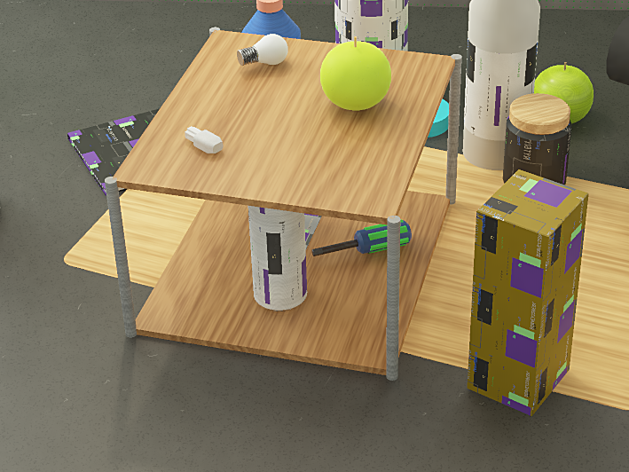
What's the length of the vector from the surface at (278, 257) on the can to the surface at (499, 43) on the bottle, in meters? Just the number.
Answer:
0.36
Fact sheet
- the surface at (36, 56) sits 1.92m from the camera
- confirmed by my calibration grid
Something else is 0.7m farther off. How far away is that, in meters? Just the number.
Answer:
2.62
